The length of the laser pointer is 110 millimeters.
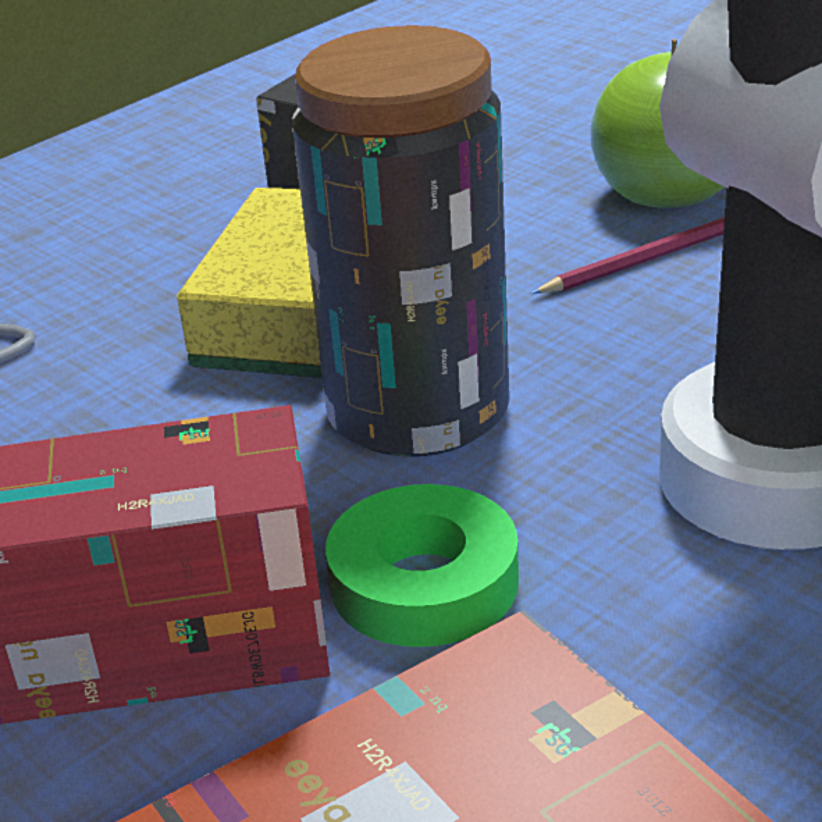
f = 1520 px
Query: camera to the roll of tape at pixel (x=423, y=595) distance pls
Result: The camera is 520 millimeters from the roll of tape at pixel (x=423, y=595).
